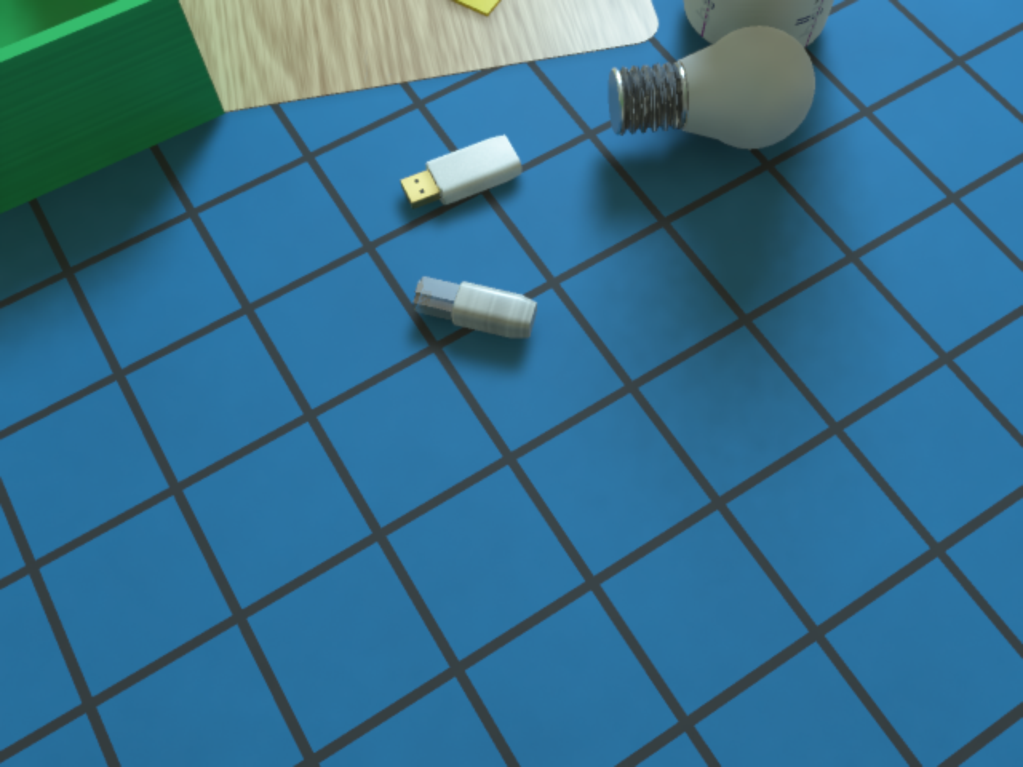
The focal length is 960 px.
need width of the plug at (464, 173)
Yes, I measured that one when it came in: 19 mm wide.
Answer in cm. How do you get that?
Physical size ≈ 1.9 cm (given)
Answer: 1.9 cm
